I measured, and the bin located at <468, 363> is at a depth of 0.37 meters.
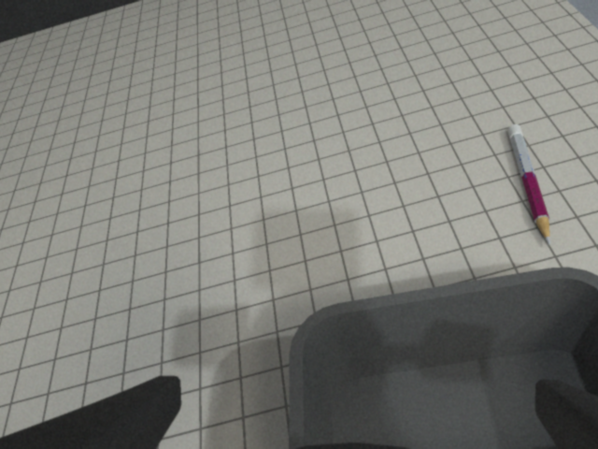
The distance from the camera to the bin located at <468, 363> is 0.37 meters.
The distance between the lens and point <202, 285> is 0.48 meters.
